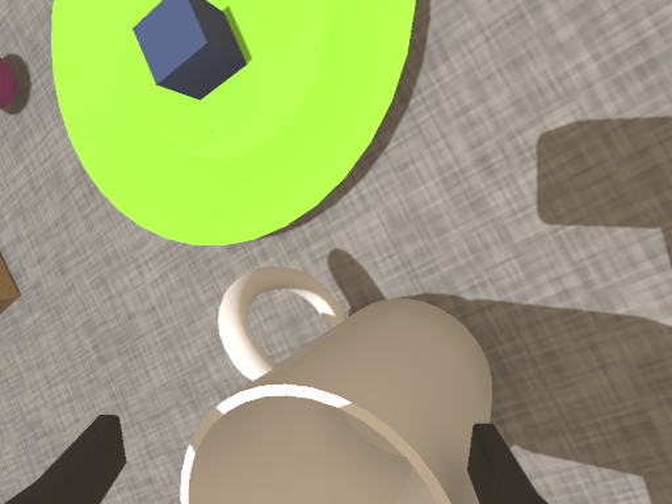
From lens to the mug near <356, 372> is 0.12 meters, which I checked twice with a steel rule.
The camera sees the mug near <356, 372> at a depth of 0.12 meters.
